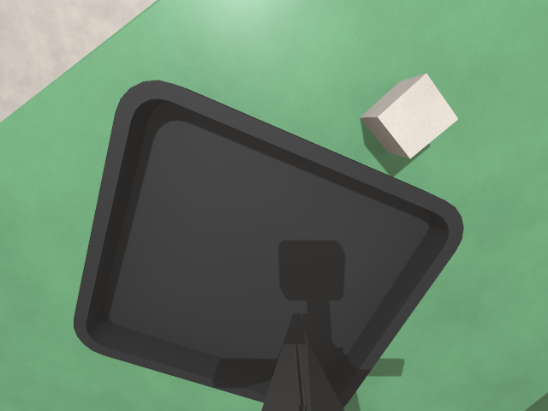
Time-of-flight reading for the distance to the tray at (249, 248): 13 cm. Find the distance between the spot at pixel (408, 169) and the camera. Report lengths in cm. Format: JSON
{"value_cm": 12}
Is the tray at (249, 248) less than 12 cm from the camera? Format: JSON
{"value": false}
